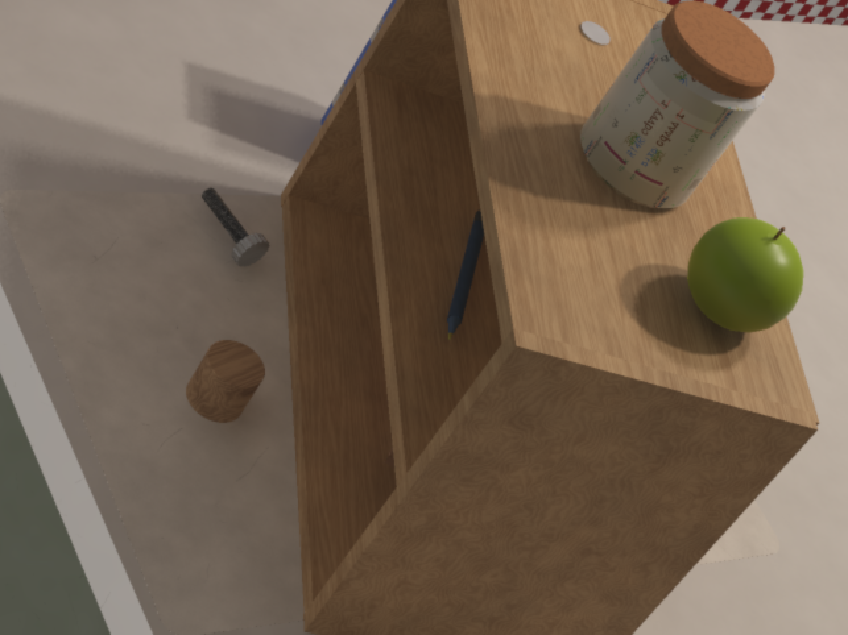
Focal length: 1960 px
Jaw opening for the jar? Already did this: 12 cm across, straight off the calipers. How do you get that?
Real span ≈ 12.0 cm (your figure)
So the width is 12.0 cm.
